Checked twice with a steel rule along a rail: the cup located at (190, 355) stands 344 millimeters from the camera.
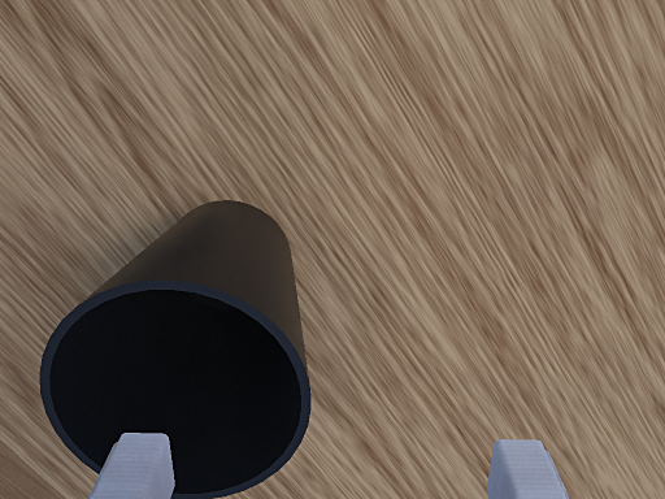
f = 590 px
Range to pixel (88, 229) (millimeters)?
roughly 370 millimeters

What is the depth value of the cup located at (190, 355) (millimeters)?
344 millimeters

